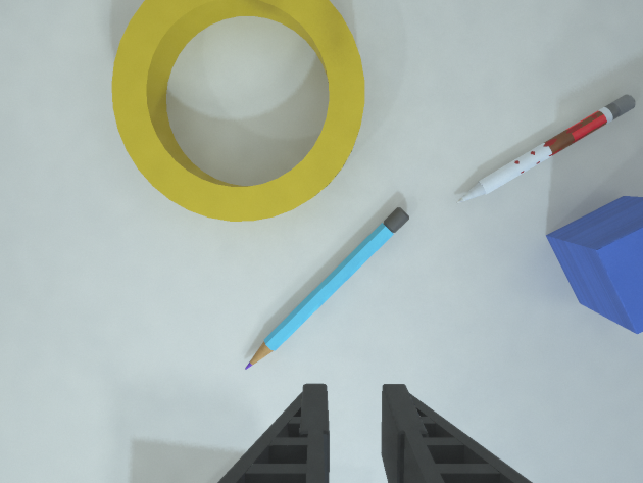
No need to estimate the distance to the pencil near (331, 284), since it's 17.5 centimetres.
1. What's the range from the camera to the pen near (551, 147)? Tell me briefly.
The depth is 16.6 centimetres.
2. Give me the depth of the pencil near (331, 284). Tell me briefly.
I'll go with the given 17.5 centimetres.
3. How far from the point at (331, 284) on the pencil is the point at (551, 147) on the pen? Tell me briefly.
8.5 centimetres
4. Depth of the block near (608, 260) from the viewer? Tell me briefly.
That's 14 centimetres.
